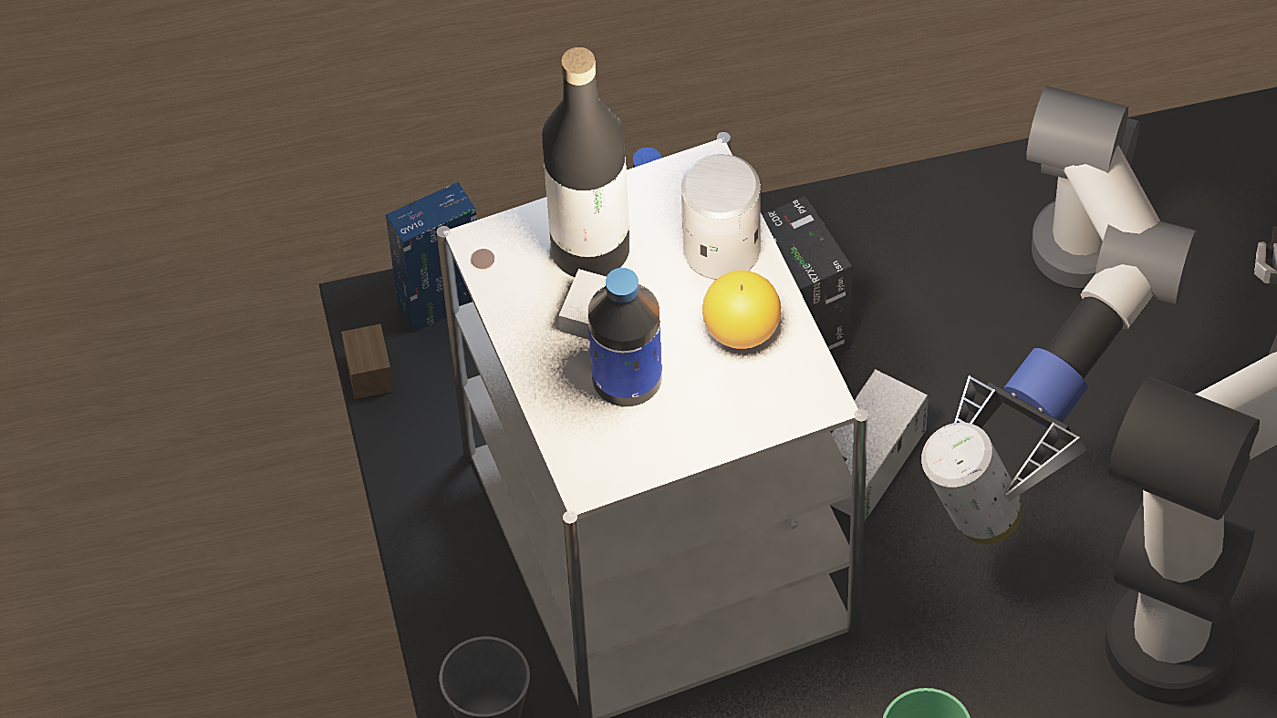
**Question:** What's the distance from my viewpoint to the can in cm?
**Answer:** 388

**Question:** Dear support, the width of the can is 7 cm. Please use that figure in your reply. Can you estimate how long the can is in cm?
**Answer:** 12

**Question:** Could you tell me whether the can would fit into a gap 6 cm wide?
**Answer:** no

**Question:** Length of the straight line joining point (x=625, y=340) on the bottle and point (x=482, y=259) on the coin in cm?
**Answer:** 24

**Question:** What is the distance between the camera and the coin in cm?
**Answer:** 385

